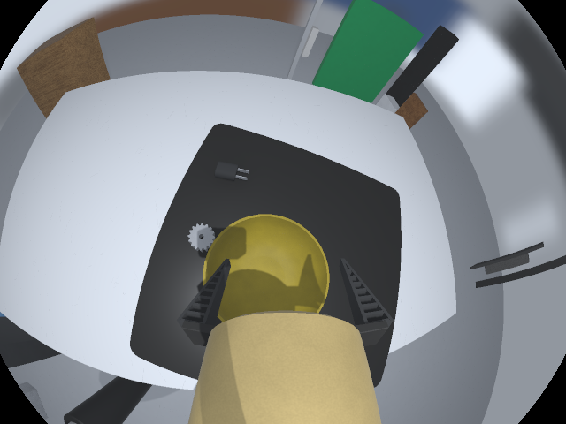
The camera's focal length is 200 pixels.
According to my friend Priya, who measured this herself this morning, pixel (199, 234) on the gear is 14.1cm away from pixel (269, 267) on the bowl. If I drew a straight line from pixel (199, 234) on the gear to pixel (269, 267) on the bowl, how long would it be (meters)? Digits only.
0.141

